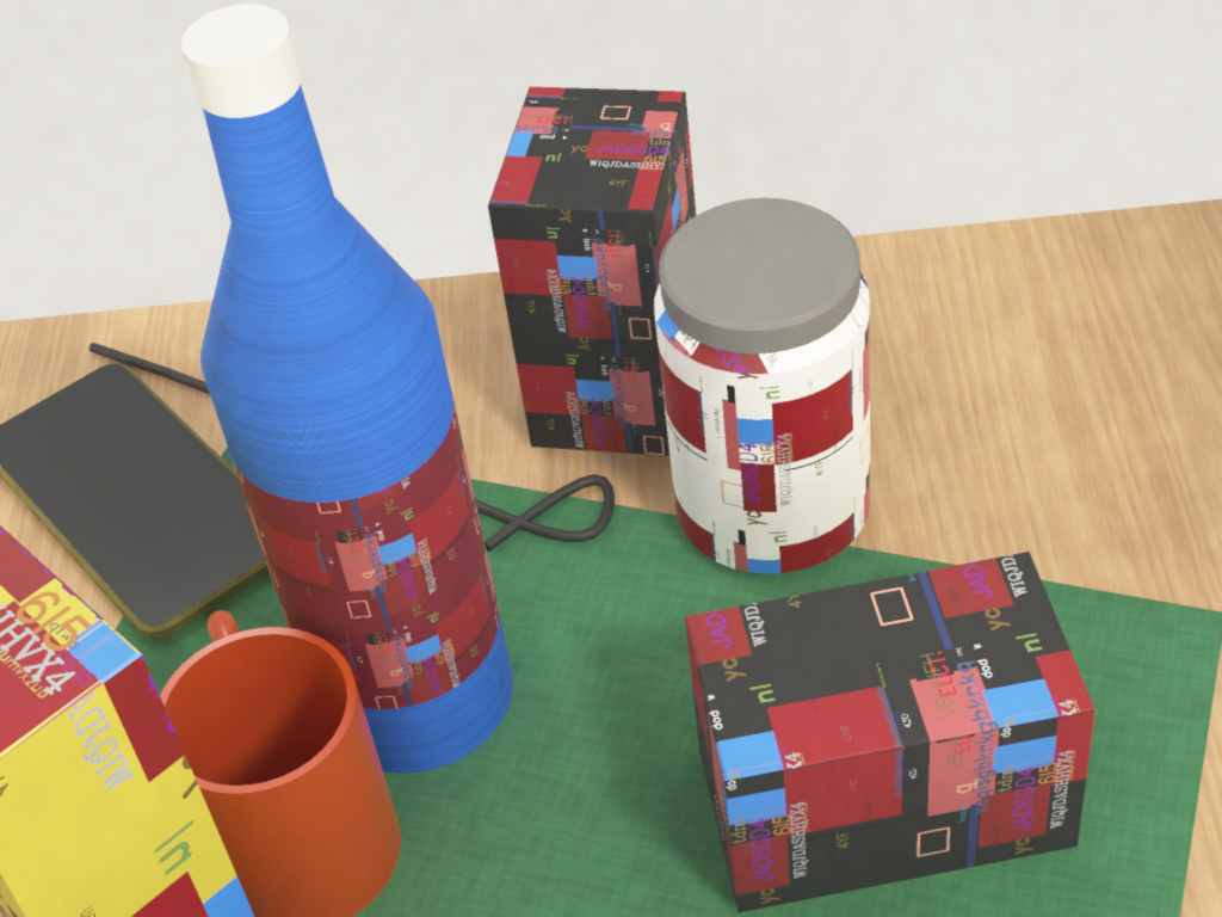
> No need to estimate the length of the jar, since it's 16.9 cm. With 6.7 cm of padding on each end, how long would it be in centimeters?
30.3
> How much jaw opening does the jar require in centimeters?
8.7
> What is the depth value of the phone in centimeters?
97
